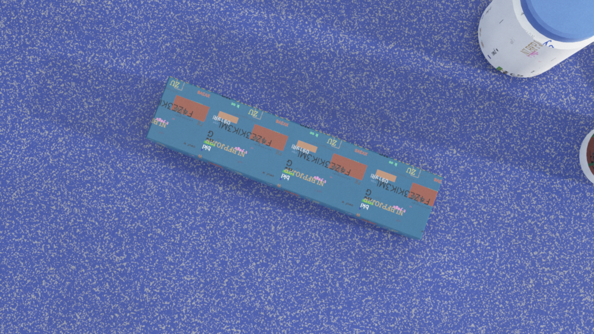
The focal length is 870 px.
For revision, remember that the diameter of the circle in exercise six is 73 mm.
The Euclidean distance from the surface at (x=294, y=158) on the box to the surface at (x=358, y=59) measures 96 mm.
